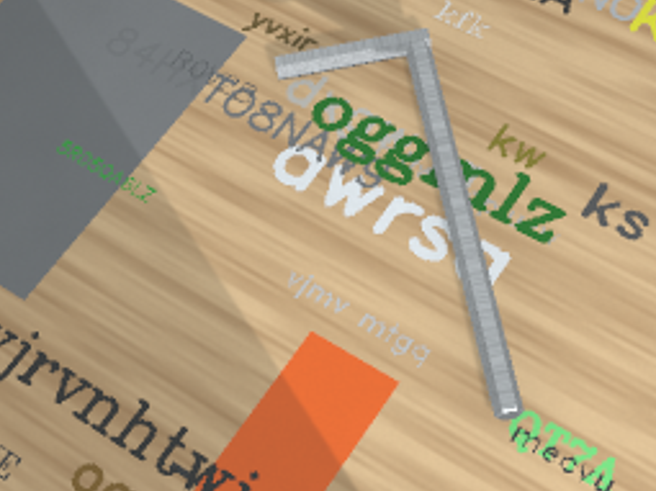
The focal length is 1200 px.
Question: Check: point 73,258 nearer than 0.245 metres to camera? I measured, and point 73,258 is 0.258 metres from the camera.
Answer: no

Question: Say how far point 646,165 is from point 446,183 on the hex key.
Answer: 0.044 metres

